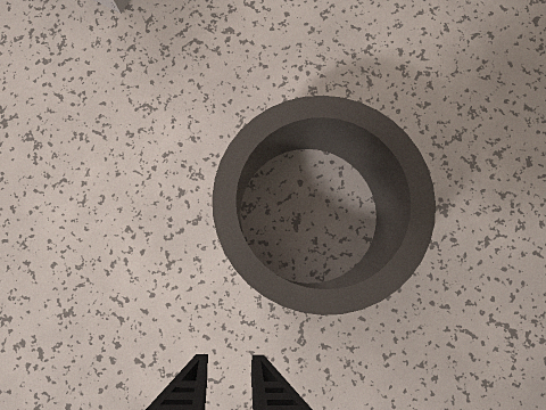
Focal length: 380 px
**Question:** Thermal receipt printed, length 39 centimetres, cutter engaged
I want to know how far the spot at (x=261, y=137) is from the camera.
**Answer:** I'd estimate 17 centimetres.

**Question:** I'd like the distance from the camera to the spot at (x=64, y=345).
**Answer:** That's 19.8 centimetres.

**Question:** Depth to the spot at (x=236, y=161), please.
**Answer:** 16.8 centimetres or so.

